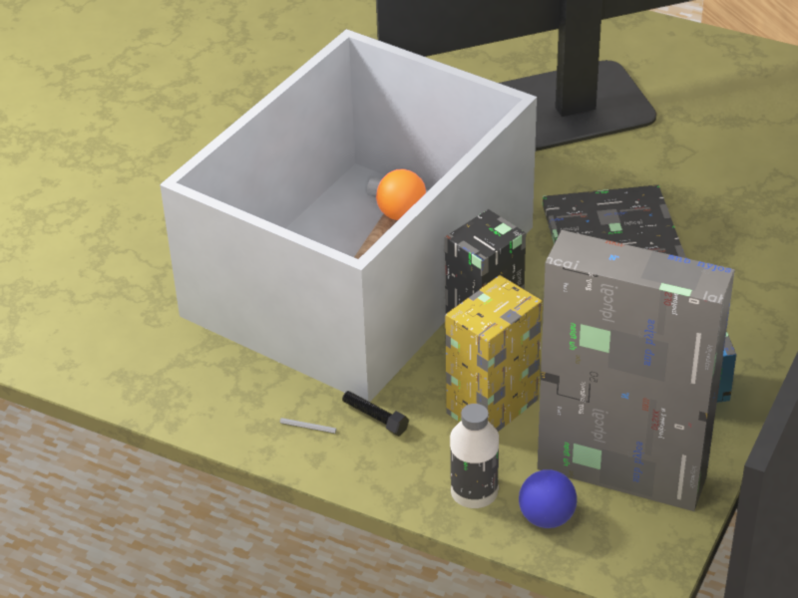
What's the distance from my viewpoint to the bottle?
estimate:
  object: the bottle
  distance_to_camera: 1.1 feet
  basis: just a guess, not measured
6.6 feet
